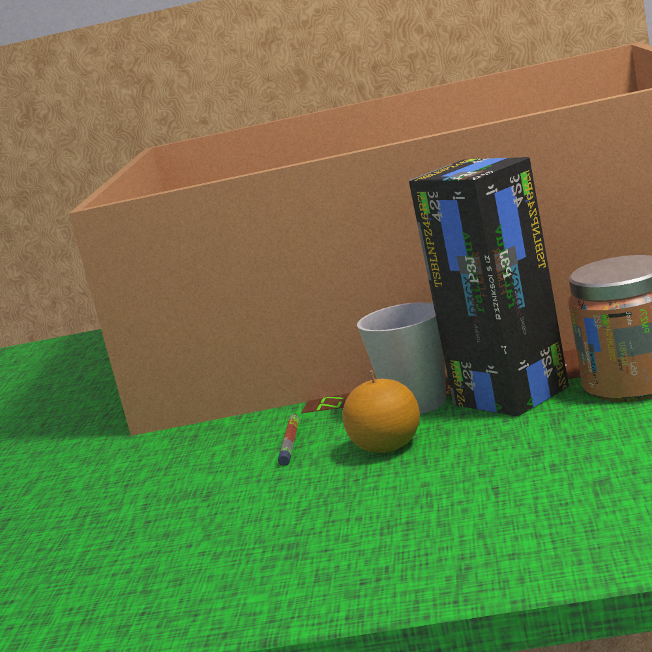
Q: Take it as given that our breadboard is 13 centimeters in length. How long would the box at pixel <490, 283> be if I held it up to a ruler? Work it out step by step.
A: Depth ≈ 101.4 cm
Edge pixels: (467, 159), (512, 415)
Span in pixels = √((512 − 467)² + (415 − 159)²) = 260 px
Focal length ≈ 1230 px
Real span = depth × span in pixels ÷ focal length = 101.4 × 260 ÷ 1230 = 21.4 cm
